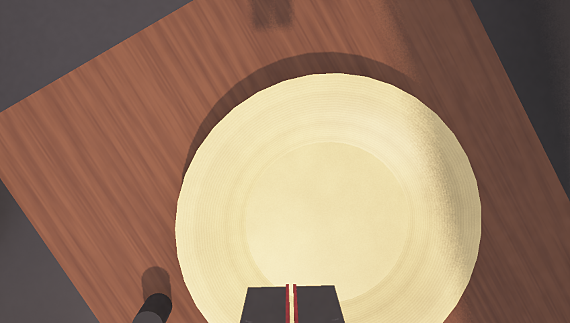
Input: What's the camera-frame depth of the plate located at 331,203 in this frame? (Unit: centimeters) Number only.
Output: 22.6
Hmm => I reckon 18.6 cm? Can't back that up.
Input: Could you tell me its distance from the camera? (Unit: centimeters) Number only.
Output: 22.6
